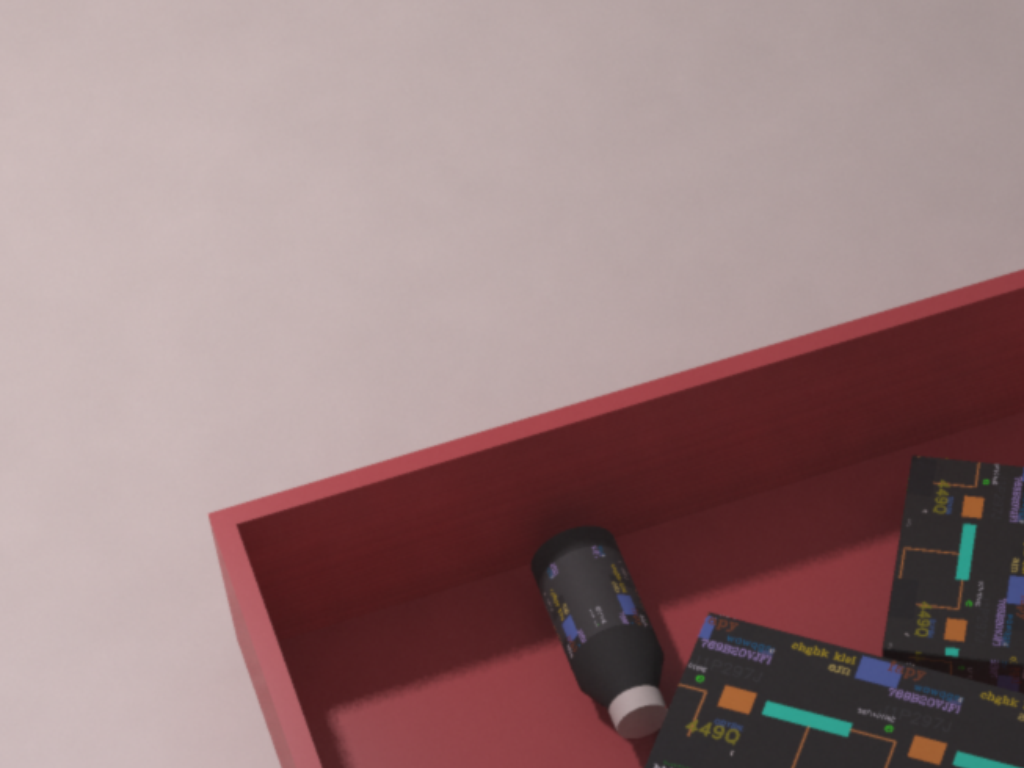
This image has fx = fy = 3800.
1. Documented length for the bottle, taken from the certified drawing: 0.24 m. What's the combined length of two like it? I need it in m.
0.48 m.
